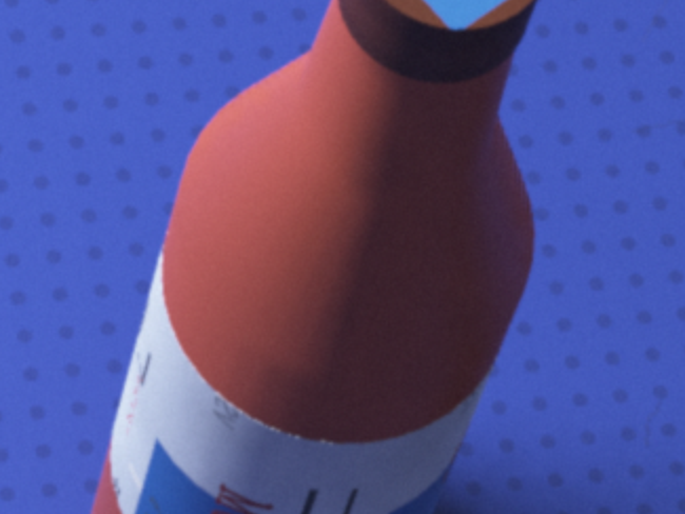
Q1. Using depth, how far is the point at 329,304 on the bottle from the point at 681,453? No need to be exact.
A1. Close to 19 cm.

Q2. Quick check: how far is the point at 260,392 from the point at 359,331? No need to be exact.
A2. 3 cm or so.

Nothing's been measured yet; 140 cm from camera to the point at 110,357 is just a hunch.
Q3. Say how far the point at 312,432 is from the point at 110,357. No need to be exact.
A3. About 14 cm, straight-line.

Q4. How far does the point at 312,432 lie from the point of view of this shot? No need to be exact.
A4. The point at 312,432 sits about 87 cm away.

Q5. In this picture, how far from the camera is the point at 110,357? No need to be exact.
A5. 100 cm from the camera.

